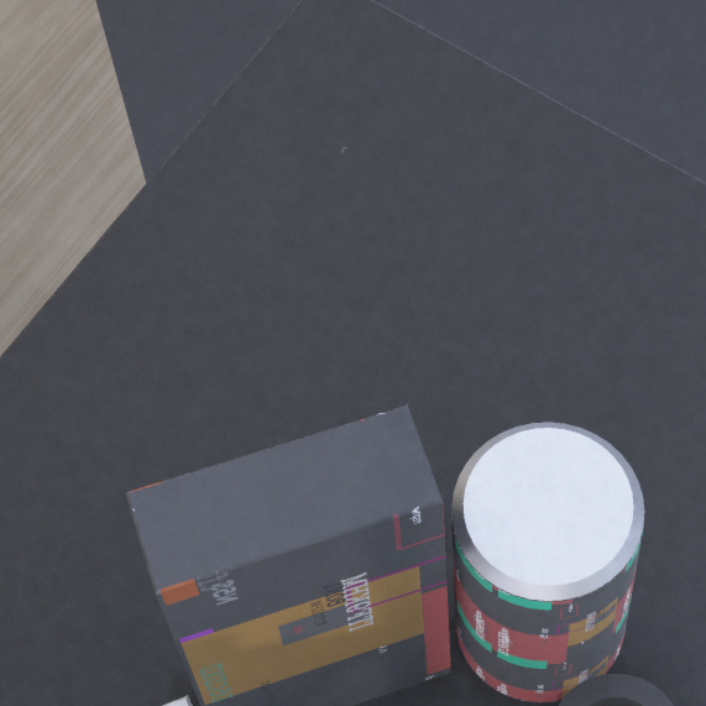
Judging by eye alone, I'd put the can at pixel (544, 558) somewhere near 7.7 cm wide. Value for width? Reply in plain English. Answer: My estimate is 6.3 cm.
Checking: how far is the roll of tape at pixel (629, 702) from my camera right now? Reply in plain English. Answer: About 81.1 cm from the camera.
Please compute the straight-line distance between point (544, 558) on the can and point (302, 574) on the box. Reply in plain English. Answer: 8.5 cm or so.
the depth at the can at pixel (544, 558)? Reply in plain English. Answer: 72.2 cm or so.
